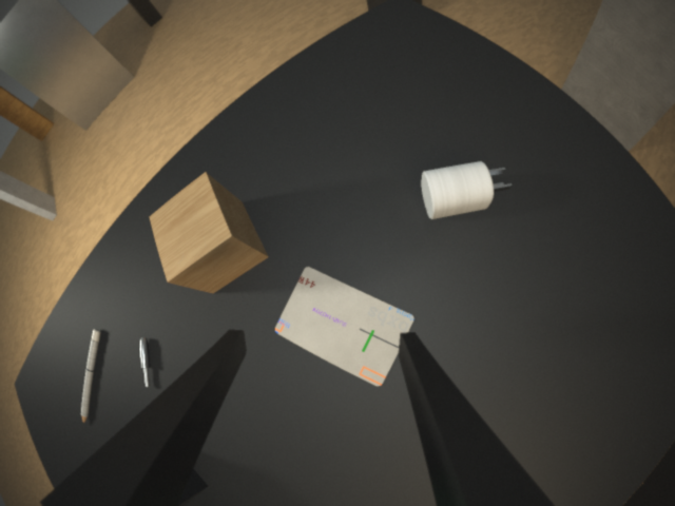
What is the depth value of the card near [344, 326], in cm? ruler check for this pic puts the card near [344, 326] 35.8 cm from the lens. 35.8 cm
